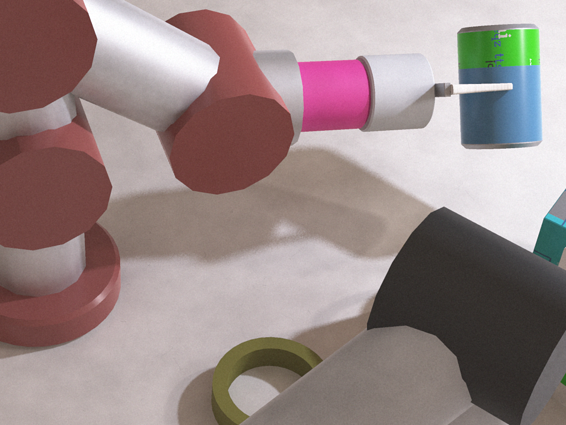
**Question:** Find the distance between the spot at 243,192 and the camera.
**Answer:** 122.1cm

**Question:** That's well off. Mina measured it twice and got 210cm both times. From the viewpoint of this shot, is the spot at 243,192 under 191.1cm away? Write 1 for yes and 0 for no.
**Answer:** 0

